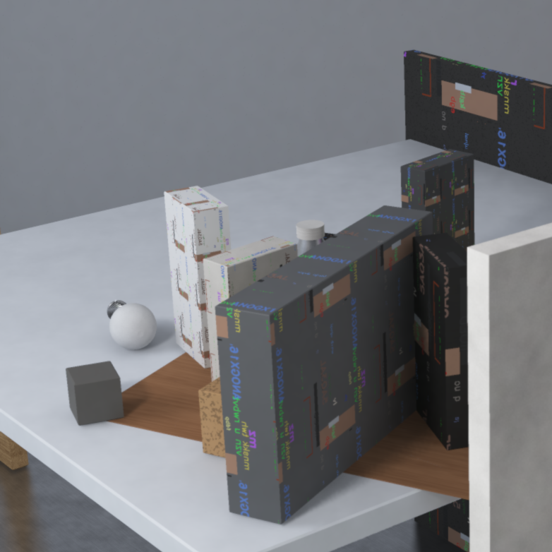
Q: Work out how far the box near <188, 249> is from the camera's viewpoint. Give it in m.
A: 1.75
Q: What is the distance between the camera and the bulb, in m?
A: 1.81
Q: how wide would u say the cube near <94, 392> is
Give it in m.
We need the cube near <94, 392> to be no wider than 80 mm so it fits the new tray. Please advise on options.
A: 0.05
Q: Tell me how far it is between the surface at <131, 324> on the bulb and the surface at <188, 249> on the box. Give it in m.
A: 0.12
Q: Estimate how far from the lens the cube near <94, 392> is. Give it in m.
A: 1.64
